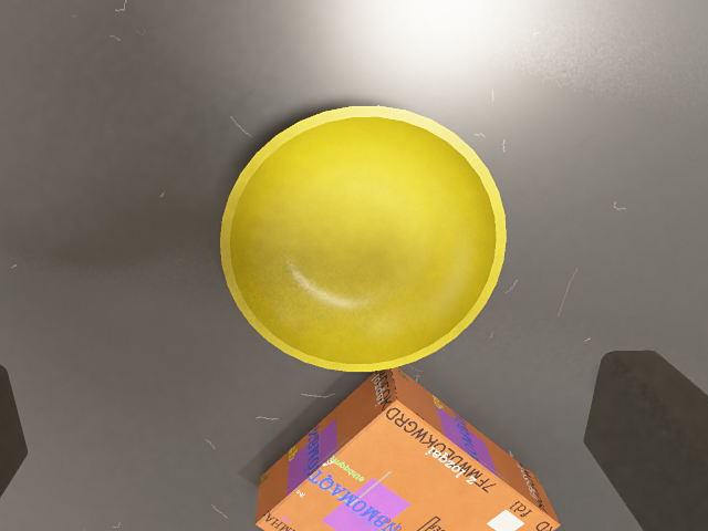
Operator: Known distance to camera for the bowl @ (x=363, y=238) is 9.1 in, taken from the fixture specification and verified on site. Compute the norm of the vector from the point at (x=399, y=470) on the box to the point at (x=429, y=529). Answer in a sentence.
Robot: It comes to 1.4 in.
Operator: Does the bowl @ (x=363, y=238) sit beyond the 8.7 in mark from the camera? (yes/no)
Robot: yes
